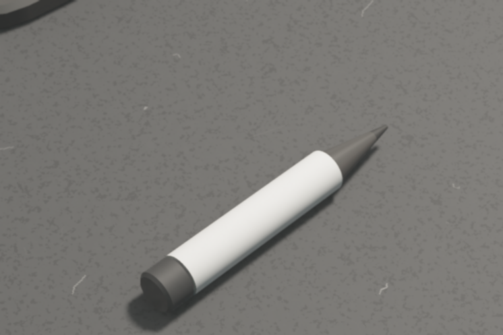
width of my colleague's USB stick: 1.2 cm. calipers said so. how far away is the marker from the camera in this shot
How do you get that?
Real span ≈ 1.3 cm
Edges: (254, 194), (280, 230)
Apparent span = sqrt((280 - 254)^2 + (230 - 194)^2) = 44 px
Focal length ≈ 1270 px
Distance = focal length * real span / apparent span = 1270 * 1.3 / 44 = 37.5 cm
